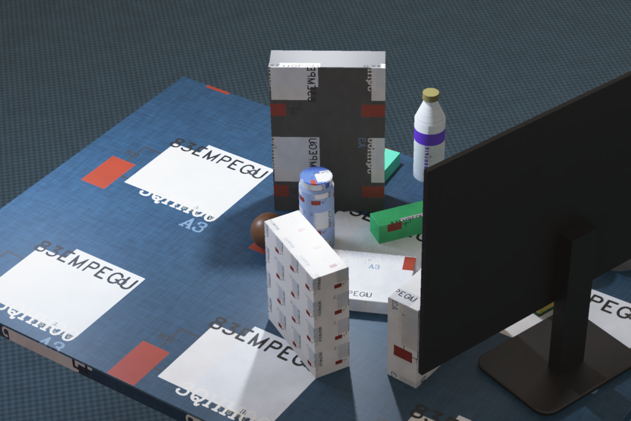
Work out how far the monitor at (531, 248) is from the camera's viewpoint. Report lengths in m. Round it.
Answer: About 2.3 m.
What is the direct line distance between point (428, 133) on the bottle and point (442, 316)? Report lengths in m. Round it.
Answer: About 0.7 m.
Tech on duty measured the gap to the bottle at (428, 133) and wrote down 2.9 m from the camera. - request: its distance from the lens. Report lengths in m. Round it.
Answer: 2.9 m.
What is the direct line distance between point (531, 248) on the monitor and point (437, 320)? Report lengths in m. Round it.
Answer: About 0.2 m.
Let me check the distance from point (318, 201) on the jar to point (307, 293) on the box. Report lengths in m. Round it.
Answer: About 0.3 m.
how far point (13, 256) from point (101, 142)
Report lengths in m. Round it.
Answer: About 0.4 m.
